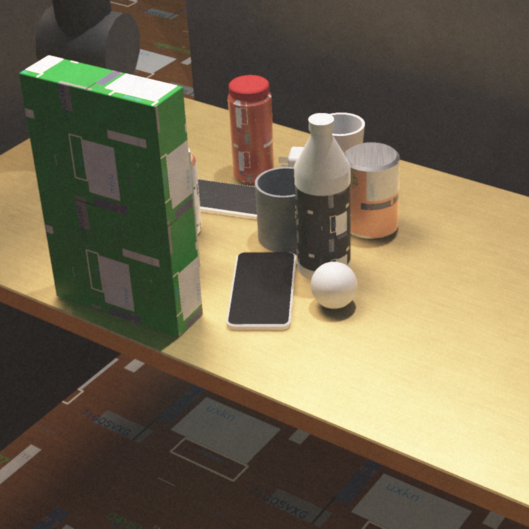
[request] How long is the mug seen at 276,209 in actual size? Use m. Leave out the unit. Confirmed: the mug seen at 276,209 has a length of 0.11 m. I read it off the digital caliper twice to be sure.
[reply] 0.11
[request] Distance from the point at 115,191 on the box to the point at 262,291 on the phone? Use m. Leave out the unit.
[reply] 0.24
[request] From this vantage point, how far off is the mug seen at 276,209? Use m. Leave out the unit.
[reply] 1.57
